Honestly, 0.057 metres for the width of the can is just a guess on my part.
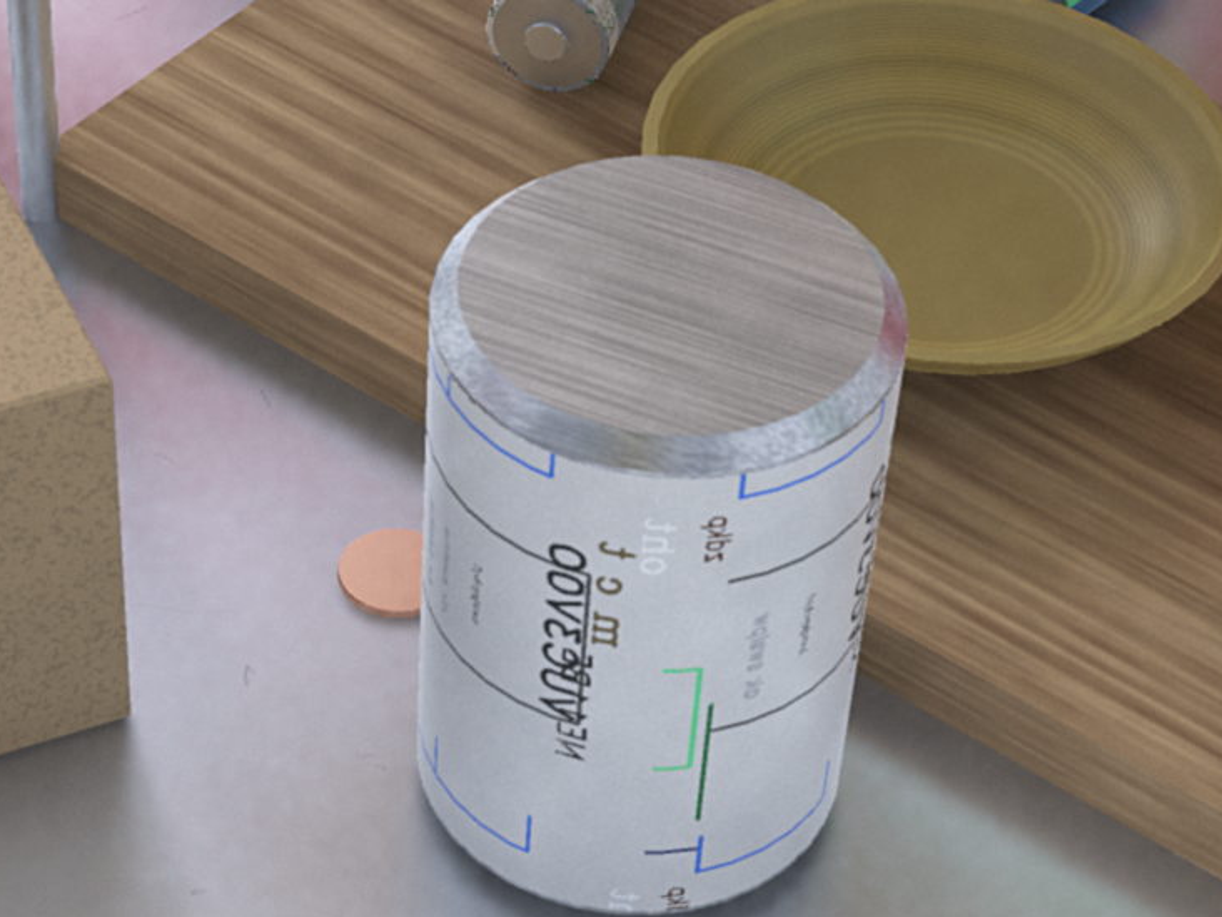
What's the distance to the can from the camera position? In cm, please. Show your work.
Real size ≈ 7.1 cm
Edges: (425, 528), (875, 541)
Size in the image = √((875 − 425)² + (541 − 528)²) = 450 px
Focal length ≈ 3610 px
Distance from the camera = focal length × real size / size in the image = 3610 × 7.1 / 450 = 57.0 cm
